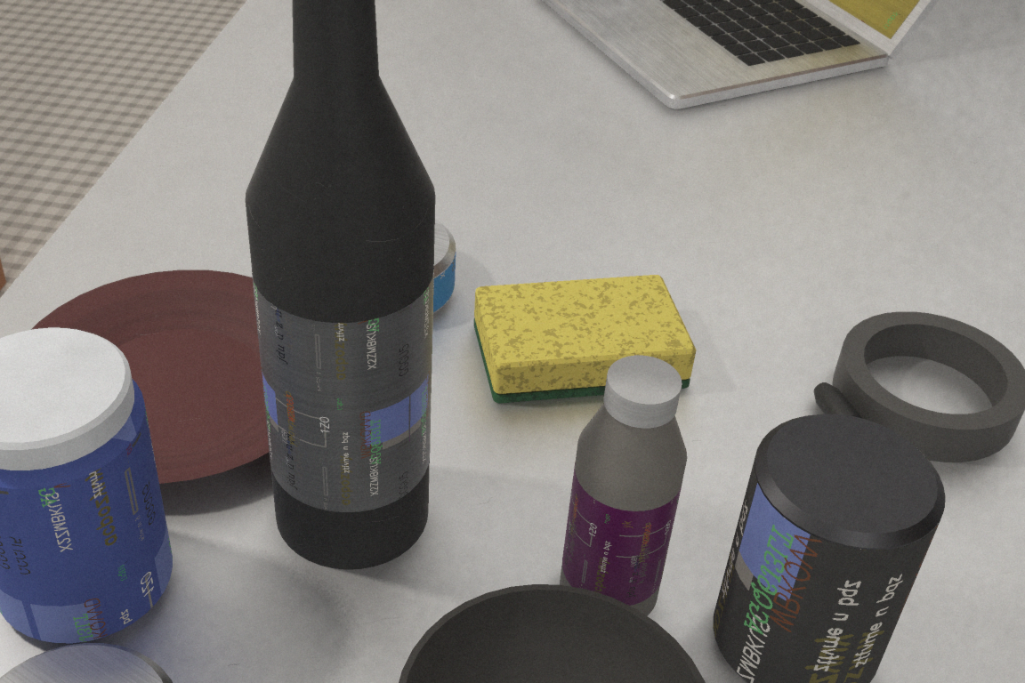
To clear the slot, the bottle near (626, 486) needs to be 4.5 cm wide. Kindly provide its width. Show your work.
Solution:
Depth ≈ 50.9 cm
Edge pixels: (573, 471), (680, 492)
Span in pixels = sqrt((680 - 573)^2 + (492 - 471)^2) = 109 px
Focal length ≈ 1210 px
Real span = depth * span in pixels / focal length = 50.9 * 109 / 1210 = 4.6 cm
